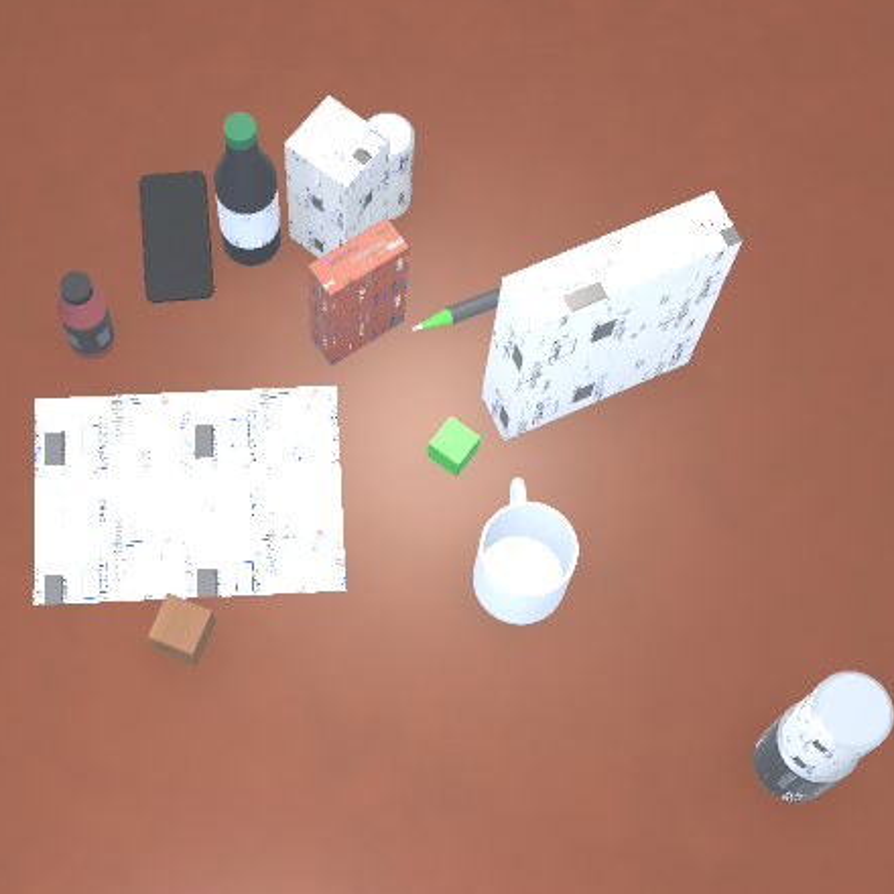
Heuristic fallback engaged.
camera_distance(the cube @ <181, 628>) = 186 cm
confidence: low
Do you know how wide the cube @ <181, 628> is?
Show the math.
Distance ≈ 174.1 cm
Endpoints: (155, 617), (205, 639)
Apparent size = sqrt((205 - 155)^2 + (639 - 617)^2) = 55 px
Focal length ≈ 1890 px
True size = distance * apparent size / focal length = 174.1 * 55 / 1890 = 5.1 cm
